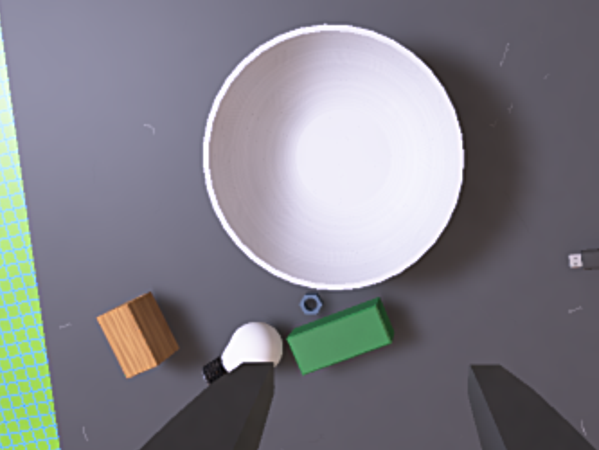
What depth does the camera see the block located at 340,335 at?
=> 395 mm
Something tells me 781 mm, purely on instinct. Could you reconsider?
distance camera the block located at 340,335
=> 395 mm
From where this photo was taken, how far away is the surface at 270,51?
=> 360 mm
